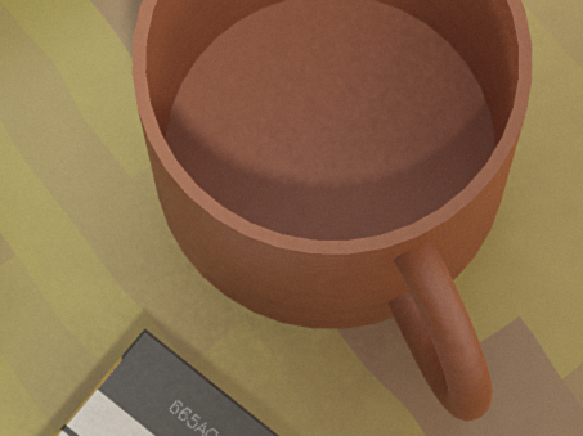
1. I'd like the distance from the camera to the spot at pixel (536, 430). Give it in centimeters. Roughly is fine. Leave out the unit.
65
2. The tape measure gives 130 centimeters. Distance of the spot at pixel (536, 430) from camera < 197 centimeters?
yes
